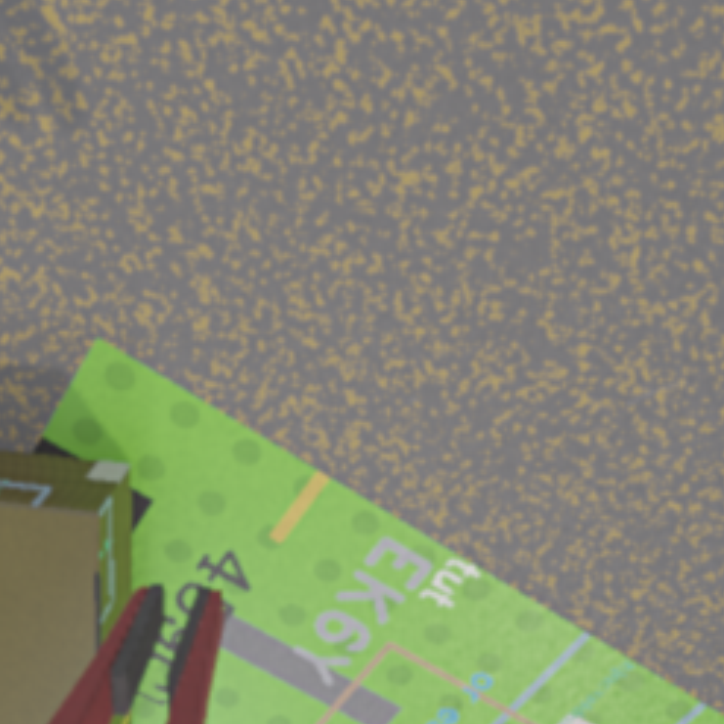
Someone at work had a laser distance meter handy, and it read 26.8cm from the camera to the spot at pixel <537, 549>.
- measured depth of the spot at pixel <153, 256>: 23.5cm
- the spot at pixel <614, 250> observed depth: 23.1cm
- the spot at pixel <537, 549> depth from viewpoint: 26.8cm
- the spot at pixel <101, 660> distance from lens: 14.5cm
